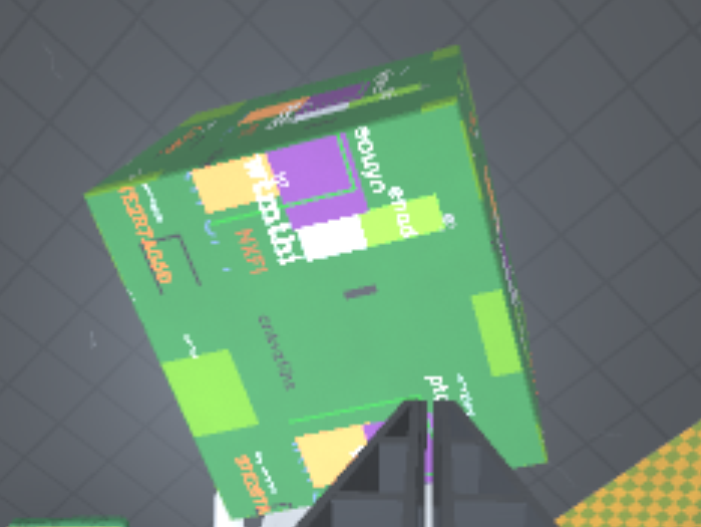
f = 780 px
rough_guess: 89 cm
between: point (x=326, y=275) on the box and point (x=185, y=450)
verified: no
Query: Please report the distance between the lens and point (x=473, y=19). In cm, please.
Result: 27.5 cm
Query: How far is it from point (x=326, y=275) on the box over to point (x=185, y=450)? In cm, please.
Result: 18.7 cm
